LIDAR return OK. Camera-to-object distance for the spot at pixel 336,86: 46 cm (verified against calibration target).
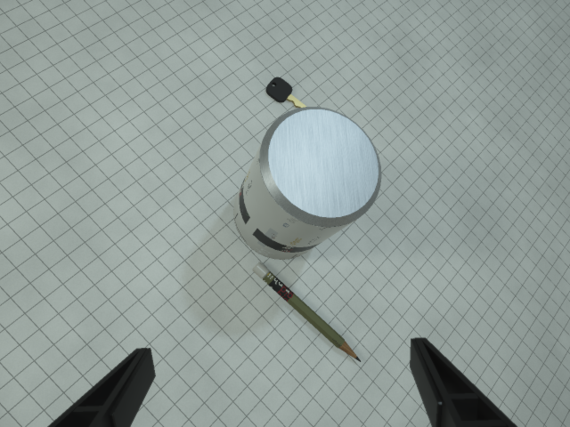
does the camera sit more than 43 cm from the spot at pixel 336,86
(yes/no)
Yes
